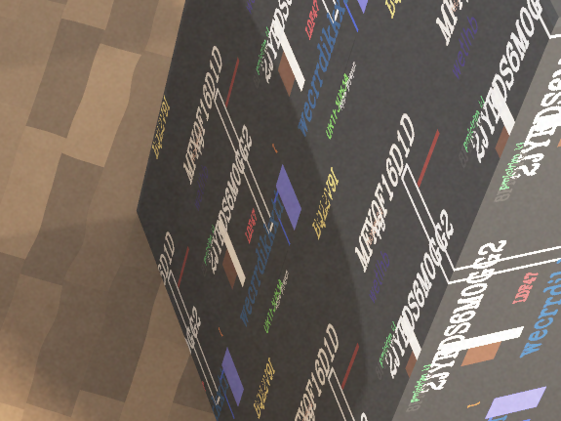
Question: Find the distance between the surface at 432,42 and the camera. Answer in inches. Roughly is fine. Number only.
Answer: 15

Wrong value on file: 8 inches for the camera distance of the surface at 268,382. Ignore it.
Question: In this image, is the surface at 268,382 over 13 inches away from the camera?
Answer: yep

